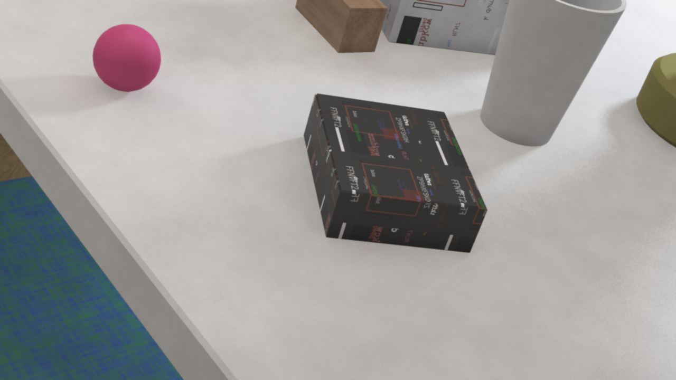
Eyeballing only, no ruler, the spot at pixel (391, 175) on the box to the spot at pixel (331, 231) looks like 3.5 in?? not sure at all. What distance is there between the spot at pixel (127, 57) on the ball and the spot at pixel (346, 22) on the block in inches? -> 6.7 in
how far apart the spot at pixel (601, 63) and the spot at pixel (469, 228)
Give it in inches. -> 12.2 in
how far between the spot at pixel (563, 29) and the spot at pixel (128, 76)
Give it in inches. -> 9.5 in
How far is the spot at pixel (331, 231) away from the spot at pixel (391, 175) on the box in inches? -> 1.6 in
